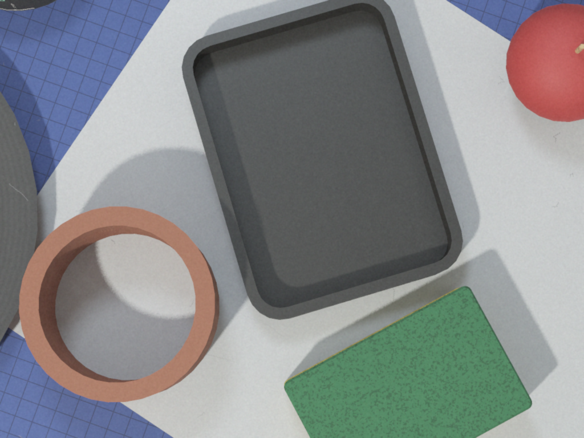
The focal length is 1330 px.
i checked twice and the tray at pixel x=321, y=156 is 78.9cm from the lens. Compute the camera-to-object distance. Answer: 78.9cm
